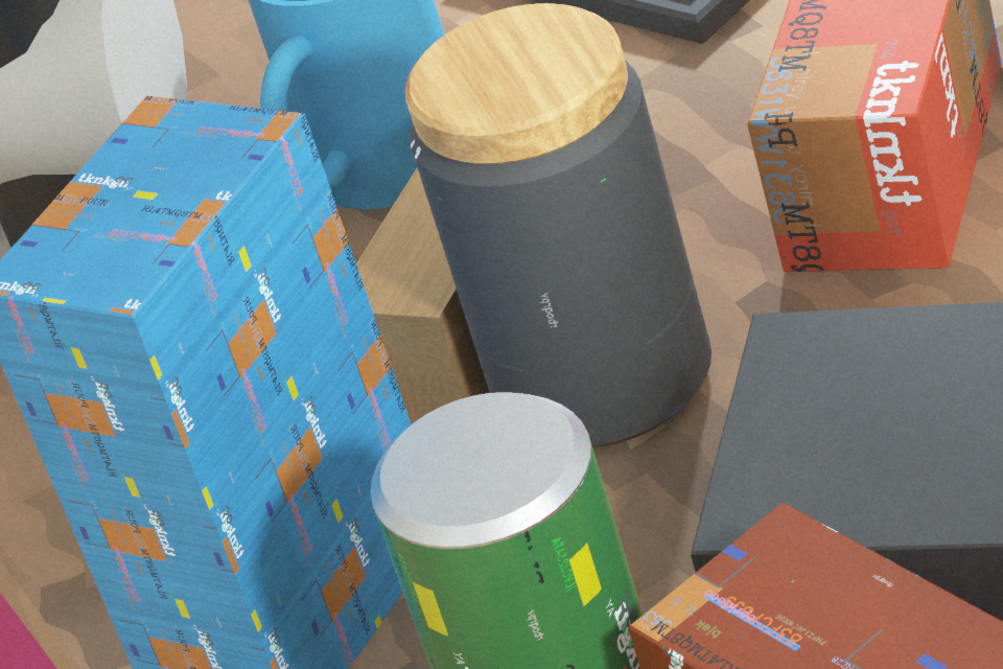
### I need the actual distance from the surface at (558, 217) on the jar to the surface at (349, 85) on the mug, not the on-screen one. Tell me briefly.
It comes to 199 millimetres.

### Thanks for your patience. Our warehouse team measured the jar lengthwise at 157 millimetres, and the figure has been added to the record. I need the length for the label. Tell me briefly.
157 millimetres.

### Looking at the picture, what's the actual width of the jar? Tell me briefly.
80 millimetres

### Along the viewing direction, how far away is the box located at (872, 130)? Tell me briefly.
The camera is 1210 millimetres from the box located at (872, 130).

